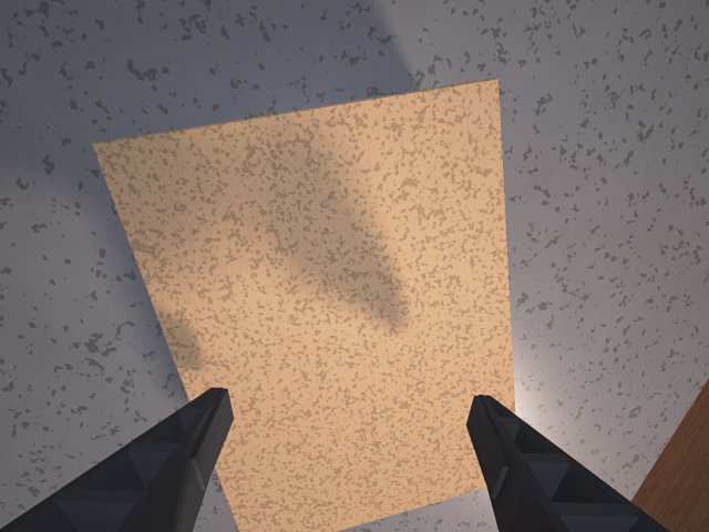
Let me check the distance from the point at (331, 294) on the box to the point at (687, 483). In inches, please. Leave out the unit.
89.6
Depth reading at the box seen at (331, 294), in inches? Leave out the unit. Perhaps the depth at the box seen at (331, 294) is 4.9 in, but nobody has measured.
5.2
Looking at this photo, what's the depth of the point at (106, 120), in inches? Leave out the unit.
6.5
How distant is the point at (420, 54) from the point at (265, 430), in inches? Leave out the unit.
8.4
